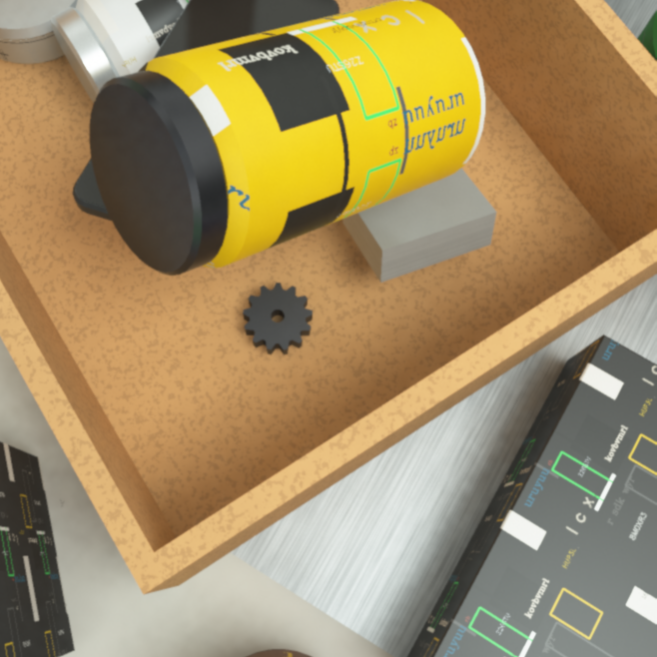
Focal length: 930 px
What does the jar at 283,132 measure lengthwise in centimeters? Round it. 16 cm end to end.
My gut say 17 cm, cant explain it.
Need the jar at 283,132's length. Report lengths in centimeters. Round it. It comes to about 16 cm.
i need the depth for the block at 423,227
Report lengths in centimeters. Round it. Approximately 45 cm.
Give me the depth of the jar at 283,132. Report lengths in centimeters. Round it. Its depth is about 33 cm.
